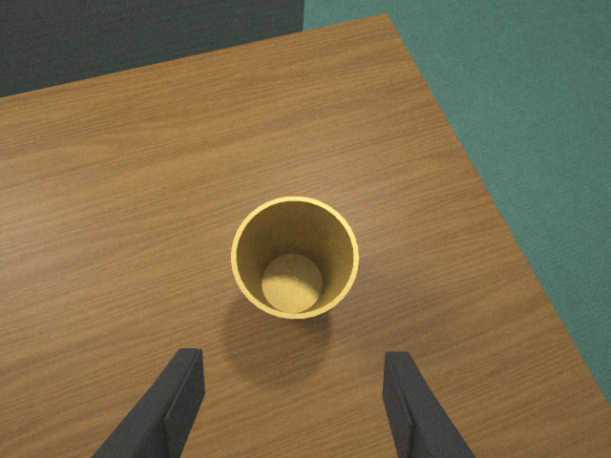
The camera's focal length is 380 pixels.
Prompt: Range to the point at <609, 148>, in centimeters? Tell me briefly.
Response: The depth is 139.4 cm.

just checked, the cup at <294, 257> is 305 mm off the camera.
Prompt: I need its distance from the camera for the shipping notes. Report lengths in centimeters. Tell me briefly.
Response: 30.5 cm.

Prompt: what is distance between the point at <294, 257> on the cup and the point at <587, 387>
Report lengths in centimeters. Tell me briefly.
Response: 24.1 cm

